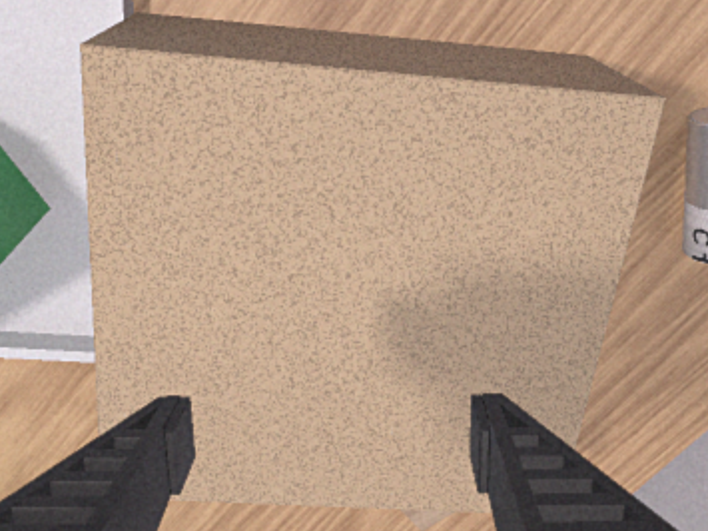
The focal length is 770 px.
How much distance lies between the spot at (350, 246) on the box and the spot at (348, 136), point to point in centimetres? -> I'd say 3.8 cm.
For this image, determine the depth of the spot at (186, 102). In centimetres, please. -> 23.6 cm from the camera.
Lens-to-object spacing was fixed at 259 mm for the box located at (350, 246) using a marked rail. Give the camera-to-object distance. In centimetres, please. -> 25.9 cm.
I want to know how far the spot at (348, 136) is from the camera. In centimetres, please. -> The depth is 24.3 cm.
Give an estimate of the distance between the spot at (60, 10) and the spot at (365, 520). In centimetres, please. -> Straight line: 28.9 cm.
